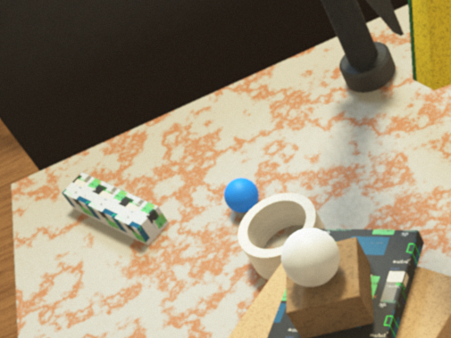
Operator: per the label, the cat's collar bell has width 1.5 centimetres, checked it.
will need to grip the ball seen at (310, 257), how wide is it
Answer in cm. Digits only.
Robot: 5.5
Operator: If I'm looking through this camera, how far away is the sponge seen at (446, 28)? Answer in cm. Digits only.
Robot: 109.9
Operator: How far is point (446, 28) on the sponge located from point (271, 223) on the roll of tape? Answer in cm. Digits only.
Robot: 40.1
